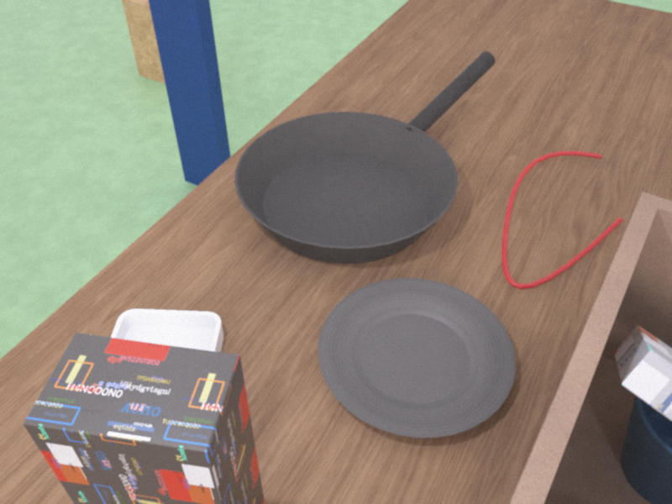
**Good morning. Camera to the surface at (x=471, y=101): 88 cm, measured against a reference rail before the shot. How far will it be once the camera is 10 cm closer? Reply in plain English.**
Going by the figure you gave, it's 78 cm.

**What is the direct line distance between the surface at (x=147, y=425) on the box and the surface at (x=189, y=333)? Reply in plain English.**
Measured in 3D, the distance from the surface at (x=147, y=425) on the box to the surface at (x=189, y=333) is 27.1 cm.

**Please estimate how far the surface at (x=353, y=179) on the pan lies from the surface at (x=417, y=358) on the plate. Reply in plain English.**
A straight line from the surface at (x=353, y=179) on the pan to the surface at (x=417, y=358) on the plate would be 26.1 cm long.

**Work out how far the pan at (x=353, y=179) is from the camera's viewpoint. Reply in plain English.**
The camera is separated from the pan at (x=353, y=179) by 74.8 cm.

